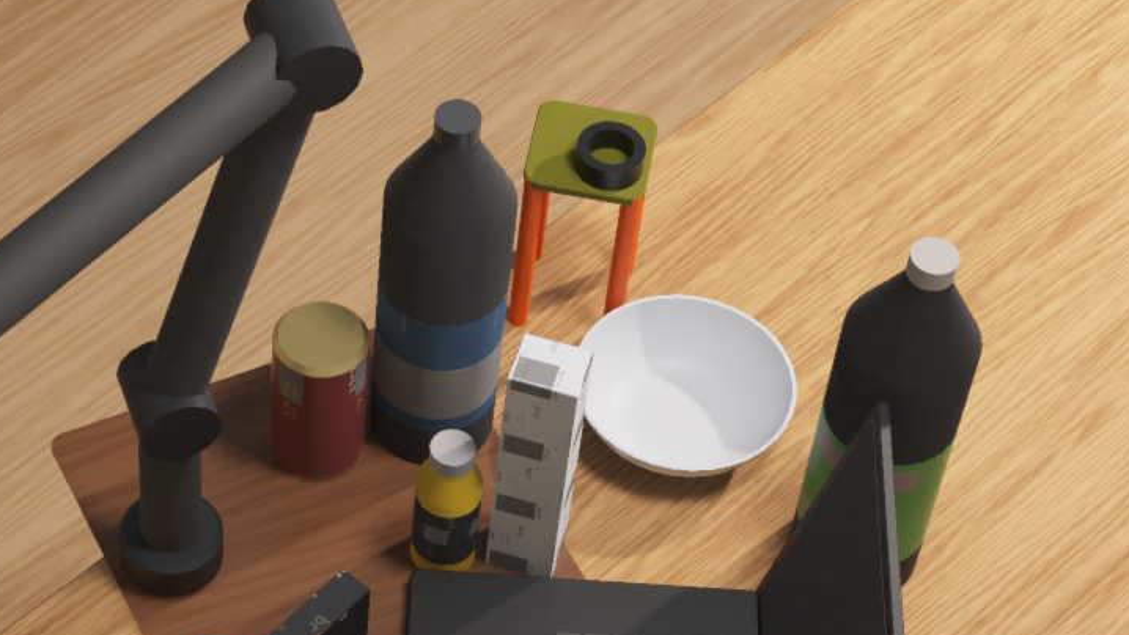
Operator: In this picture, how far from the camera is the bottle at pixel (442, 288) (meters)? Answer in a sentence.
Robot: I'd say 2.03 metres.
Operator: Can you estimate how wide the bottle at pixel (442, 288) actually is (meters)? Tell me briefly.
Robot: Close to 0.09 metres.
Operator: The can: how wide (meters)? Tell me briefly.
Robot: Around 0.06 metres, I'd say.
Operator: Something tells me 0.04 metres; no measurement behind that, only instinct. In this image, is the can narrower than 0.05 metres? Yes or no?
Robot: No
